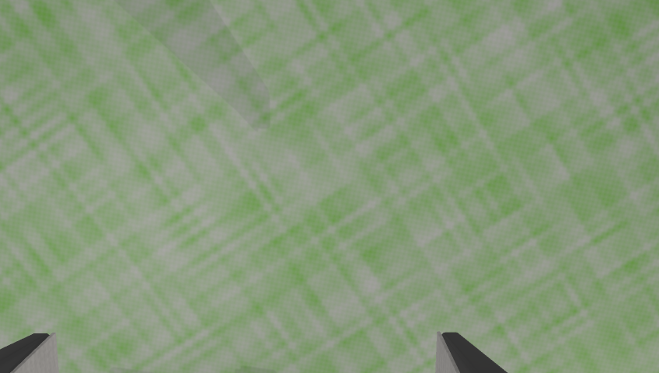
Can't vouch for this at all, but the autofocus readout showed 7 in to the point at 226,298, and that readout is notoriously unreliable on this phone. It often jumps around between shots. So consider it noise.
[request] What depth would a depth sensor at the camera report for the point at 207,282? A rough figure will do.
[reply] The z-distance from the camera to the point at 207,282 is 8 in.
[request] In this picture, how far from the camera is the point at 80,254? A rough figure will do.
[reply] The range from the camera to the point at 80,254 is 7 in.
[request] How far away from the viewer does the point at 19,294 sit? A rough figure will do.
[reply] Relative to the camera, the point at 19,294 sits at a depth of 8 in.
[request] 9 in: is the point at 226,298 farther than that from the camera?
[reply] no
